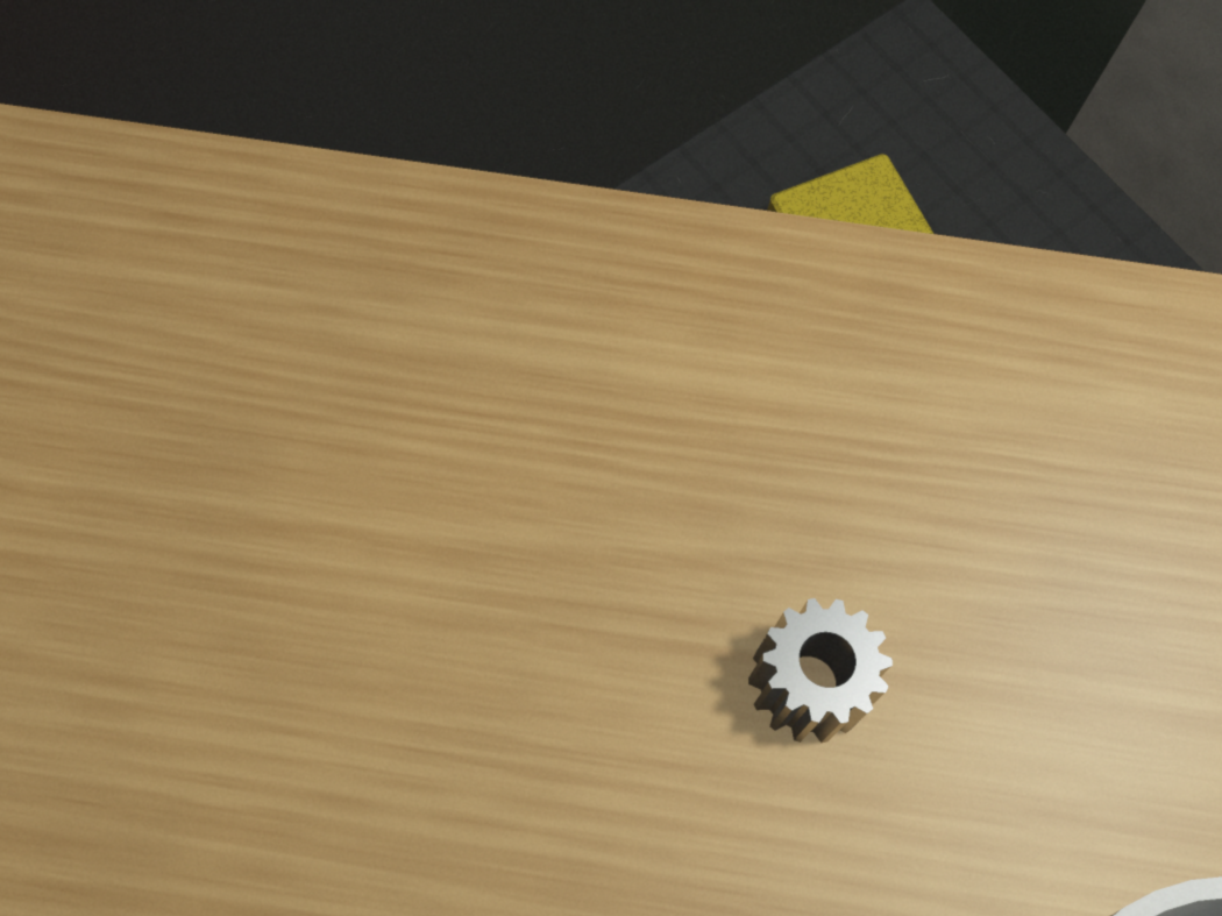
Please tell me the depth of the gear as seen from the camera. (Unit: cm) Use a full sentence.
The depth at the gear is 32.9 cm.
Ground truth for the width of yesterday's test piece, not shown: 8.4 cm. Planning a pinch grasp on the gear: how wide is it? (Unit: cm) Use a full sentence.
The gear measures 2.6 cm across.
